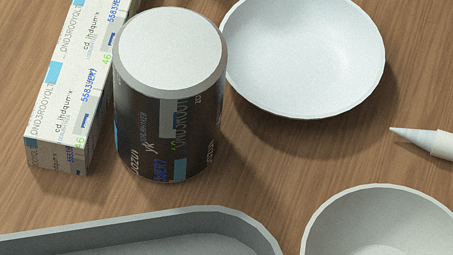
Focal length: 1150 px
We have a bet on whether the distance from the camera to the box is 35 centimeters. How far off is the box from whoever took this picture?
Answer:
81.6 centimeters
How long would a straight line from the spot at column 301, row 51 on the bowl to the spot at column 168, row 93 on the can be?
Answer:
18.5 centimeters
